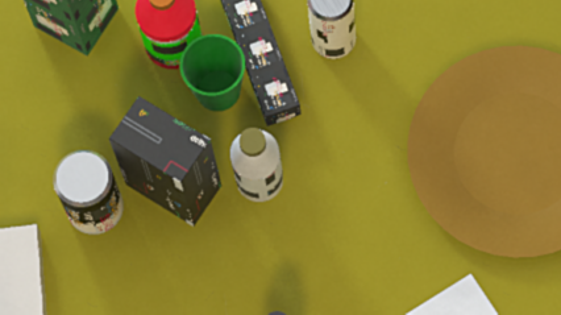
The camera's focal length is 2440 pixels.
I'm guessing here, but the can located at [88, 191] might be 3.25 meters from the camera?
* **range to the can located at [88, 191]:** 2.72 meters
